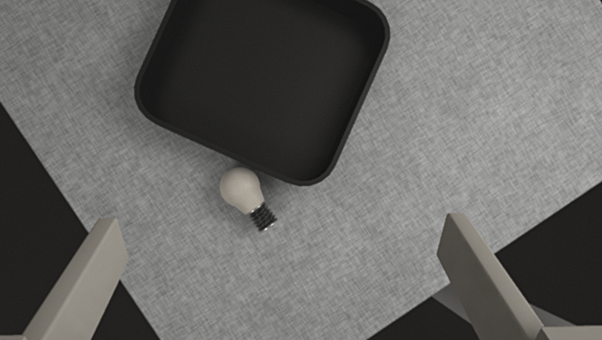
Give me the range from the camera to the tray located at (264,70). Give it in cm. 44
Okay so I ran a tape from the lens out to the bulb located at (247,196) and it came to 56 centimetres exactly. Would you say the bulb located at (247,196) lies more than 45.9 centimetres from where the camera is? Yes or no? Yes
